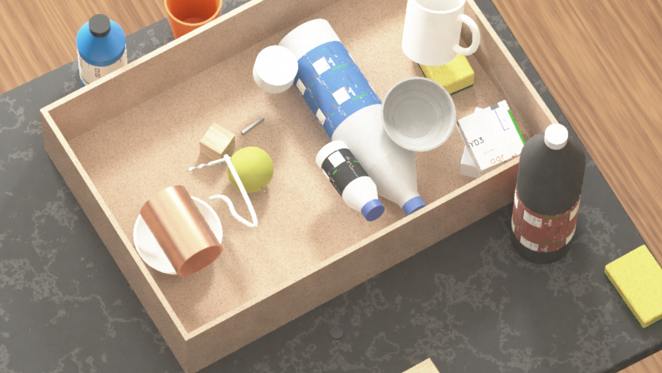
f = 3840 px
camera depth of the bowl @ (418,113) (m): 5.3
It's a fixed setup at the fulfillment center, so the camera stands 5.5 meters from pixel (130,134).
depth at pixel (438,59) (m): 5.43
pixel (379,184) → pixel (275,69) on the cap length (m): 0.22
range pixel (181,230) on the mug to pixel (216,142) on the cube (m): 0.2
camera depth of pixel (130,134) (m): 5.5
